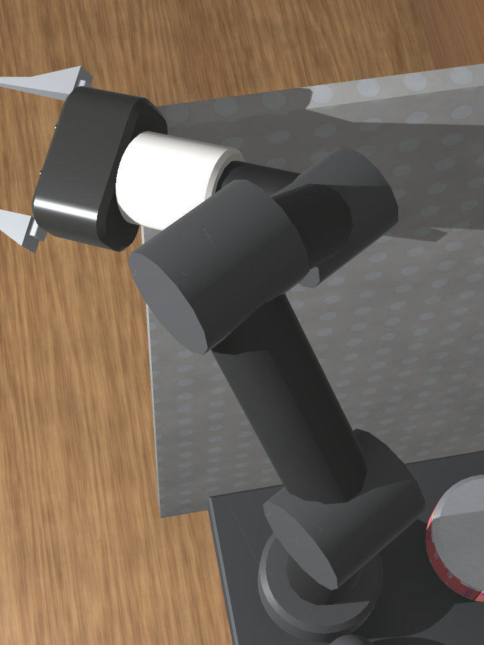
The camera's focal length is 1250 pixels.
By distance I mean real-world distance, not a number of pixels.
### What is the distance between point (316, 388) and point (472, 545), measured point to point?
Straight line: 25 cm.

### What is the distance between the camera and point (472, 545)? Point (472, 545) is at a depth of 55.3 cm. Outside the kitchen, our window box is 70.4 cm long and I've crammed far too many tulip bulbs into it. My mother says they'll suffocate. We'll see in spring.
No need to estimate: it's 55.3 cm.

